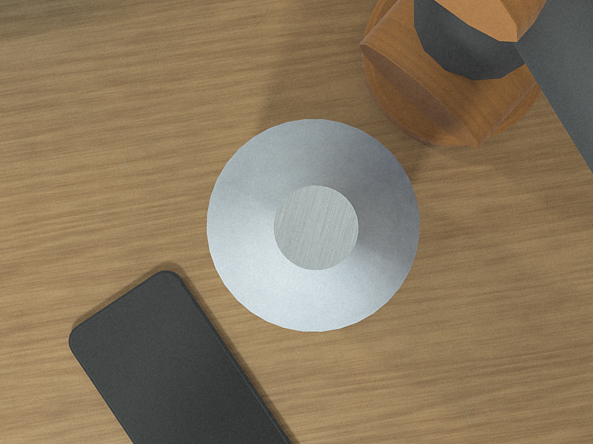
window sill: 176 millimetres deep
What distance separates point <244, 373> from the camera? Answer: Estimated at 777 millimetres.
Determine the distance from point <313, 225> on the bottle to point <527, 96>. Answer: Looks like 310 millimetres.
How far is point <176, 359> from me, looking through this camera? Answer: 773 millimetres or so.
